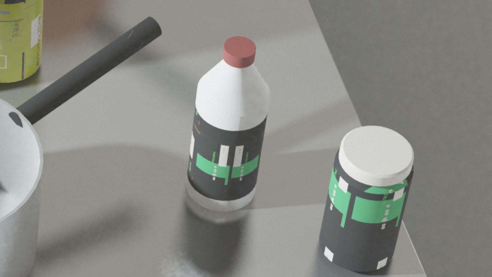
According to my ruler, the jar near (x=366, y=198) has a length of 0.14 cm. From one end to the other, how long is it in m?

That 0.14 cm doesn't fit this picture. I'd estimate 0.14 metres.

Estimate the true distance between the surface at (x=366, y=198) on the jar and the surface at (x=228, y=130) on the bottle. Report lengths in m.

I'd say 0.15 metres.

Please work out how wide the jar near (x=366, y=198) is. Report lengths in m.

Around 0.07 metres across.

